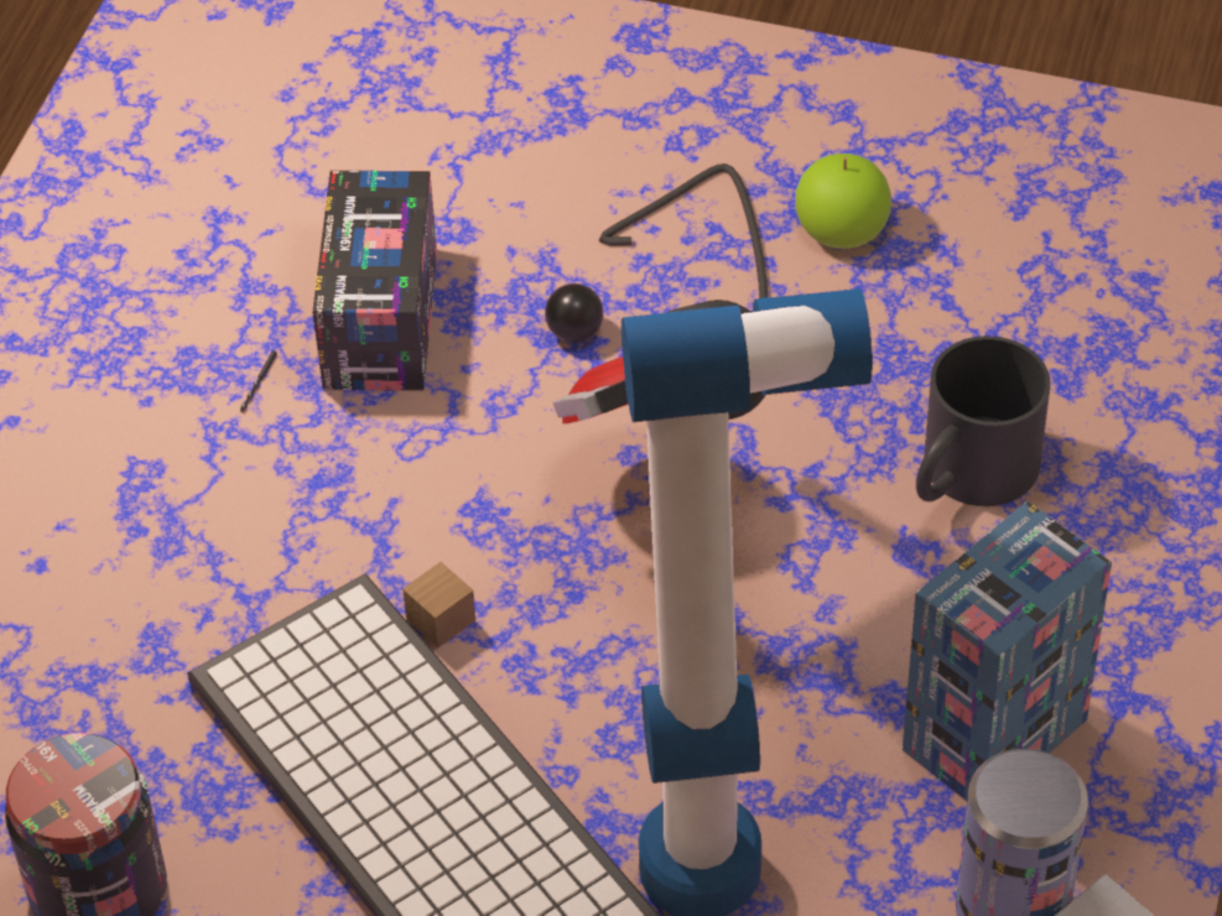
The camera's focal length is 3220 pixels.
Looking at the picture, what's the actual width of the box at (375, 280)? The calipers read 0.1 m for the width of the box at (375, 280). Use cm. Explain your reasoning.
True span ≈ 10.0 cm (as stated)
No estimate is needed, so the answer is 10.0 cm.
